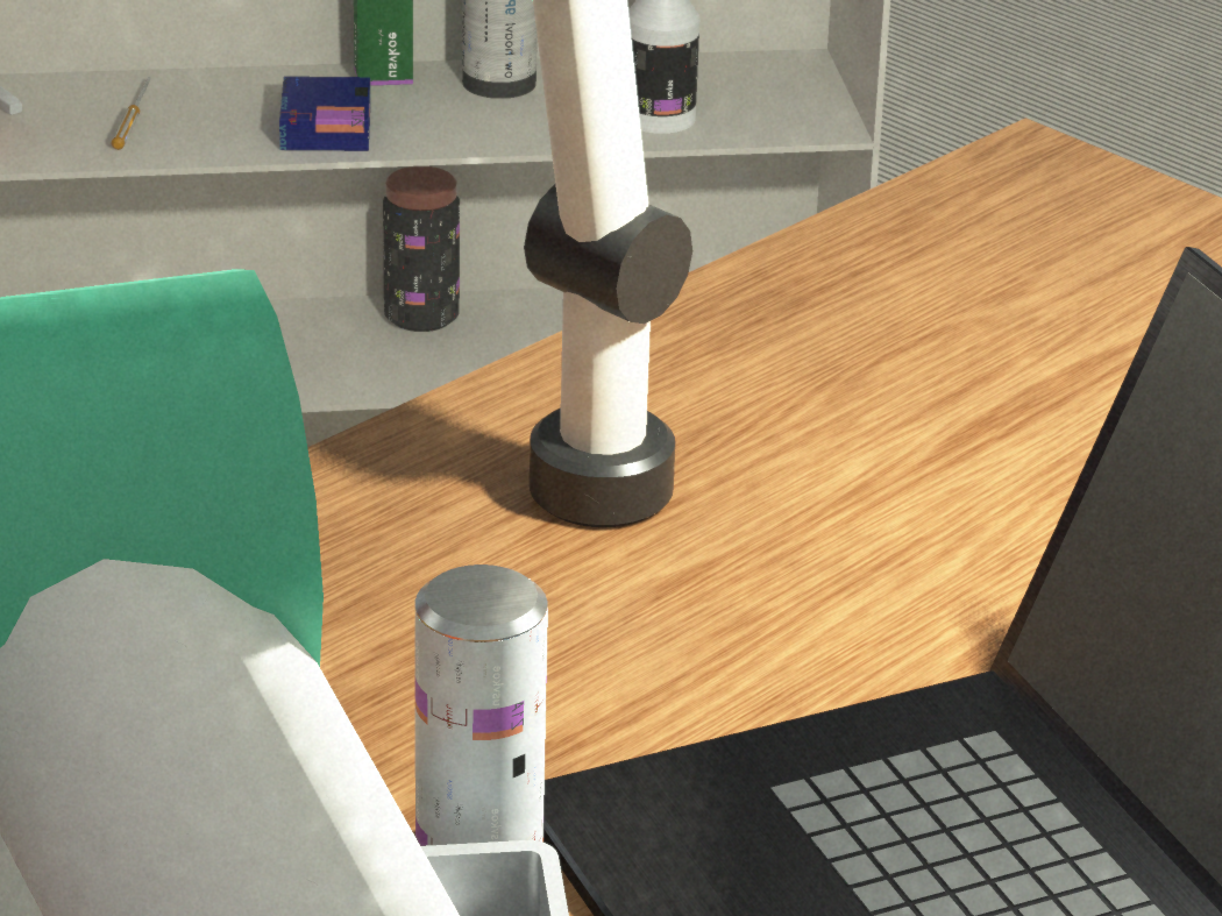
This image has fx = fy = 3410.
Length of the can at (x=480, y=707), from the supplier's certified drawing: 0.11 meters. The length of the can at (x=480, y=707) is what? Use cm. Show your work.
True size ≈ 11.0 cm, as given
Answer: 11.0 cm
